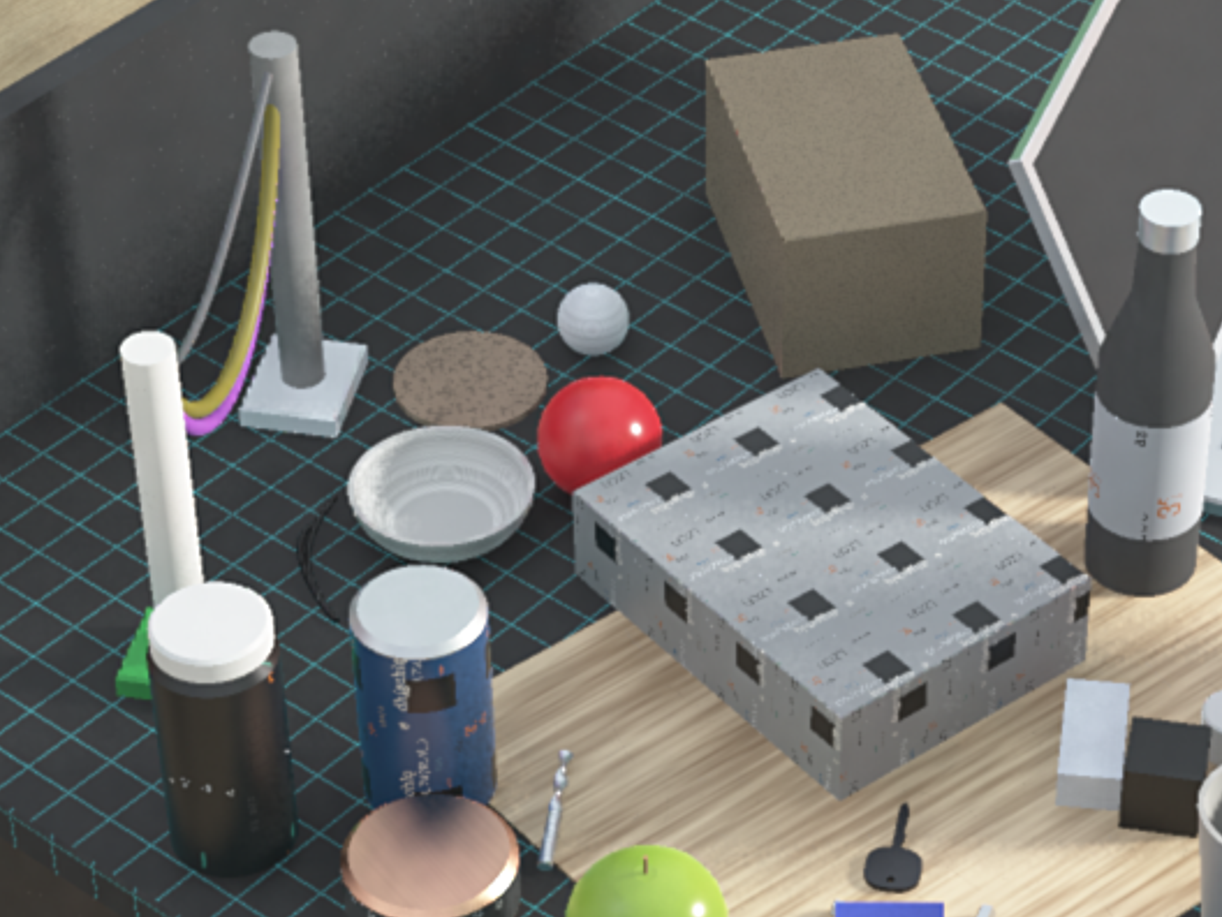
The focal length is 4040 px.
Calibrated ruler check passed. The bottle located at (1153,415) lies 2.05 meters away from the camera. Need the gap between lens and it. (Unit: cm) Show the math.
Distance from the camera = 205.0 cm (your figure)
No estimate is needed, so the answer is 205.0 cm.
